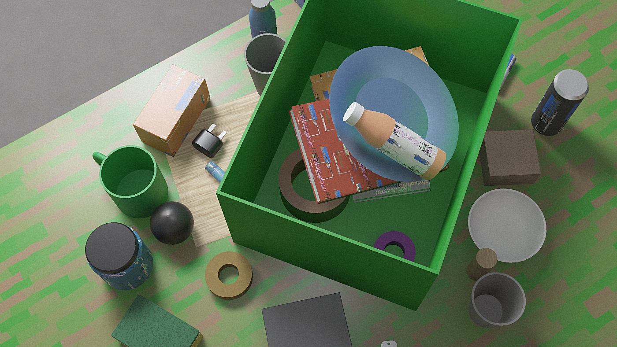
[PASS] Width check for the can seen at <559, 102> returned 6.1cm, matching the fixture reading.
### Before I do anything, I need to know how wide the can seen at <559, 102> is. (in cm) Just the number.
6.1

